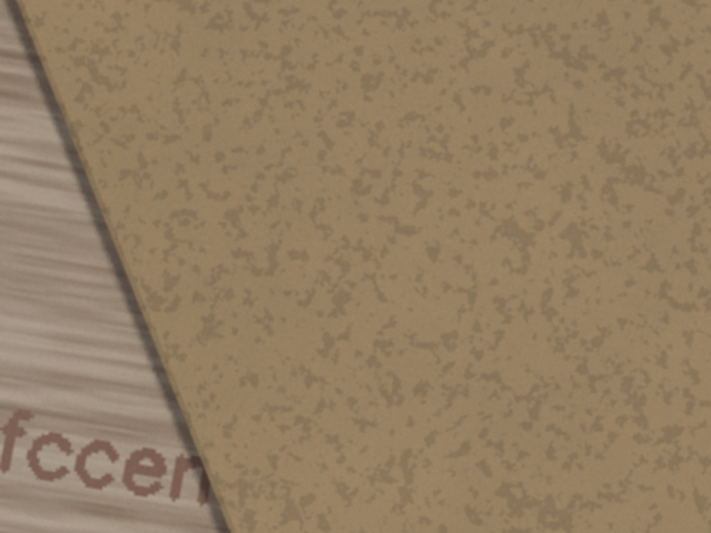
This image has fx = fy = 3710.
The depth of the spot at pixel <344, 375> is 55 centimeters.
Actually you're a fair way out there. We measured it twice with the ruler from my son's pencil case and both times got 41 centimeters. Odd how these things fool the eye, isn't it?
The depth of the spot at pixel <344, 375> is 41 centimeters.
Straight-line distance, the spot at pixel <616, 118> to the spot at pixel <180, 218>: 5 centimeters.
